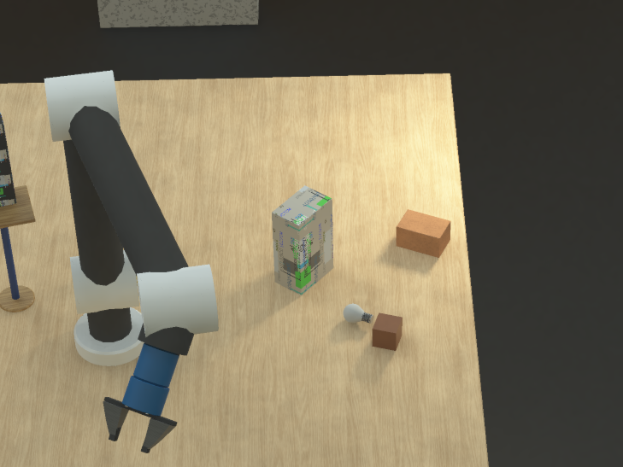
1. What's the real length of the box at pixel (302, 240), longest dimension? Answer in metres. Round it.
0.2 meters.
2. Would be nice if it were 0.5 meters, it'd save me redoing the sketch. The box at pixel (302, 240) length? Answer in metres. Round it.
0.2 meters.
